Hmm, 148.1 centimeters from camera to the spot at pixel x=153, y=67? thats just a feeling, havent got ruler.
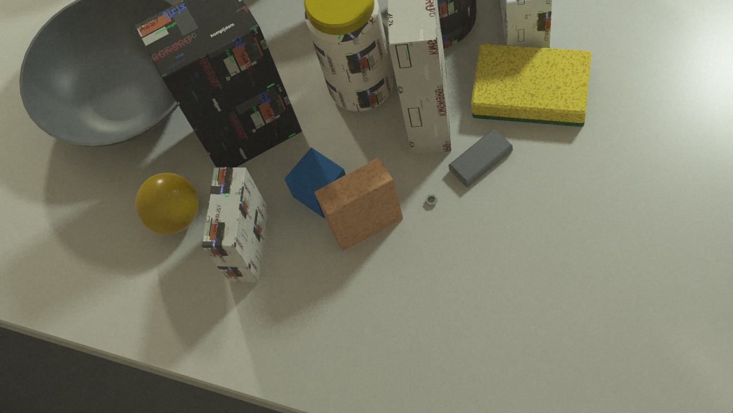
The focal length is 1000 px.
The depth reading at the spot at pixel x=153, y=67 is 101.3 centimeters.
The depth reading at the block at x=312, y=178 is 89.7 centimeters.
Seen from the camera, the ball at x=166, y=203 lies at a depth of 89 centimeters.
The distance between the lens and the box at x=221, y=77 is 83.3 centimeters.
